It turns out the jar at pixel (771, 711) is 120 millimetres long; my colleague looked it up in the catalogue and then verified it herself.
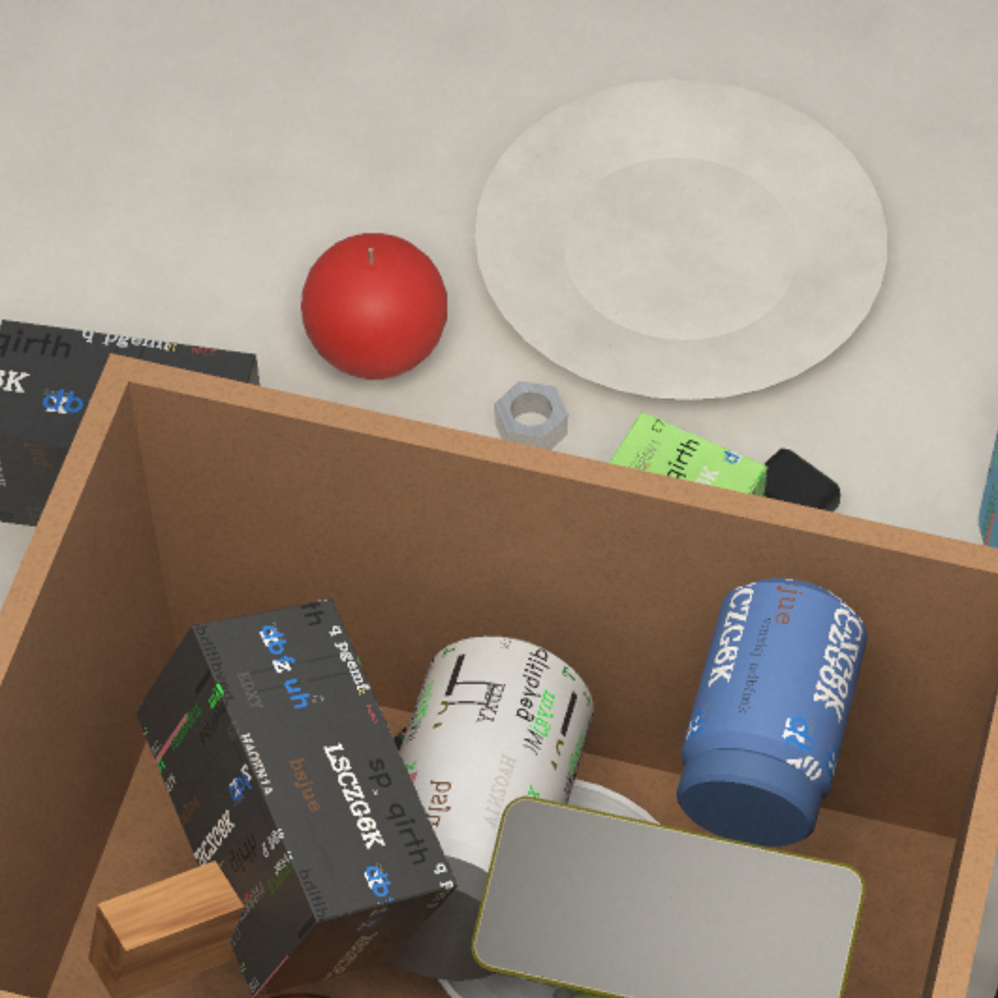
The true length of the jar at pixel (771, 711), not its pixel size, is 120 millimetres.
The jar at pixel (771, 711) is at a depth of 1353 millimetres.
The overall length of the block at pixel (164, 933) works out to 71 millimetres.
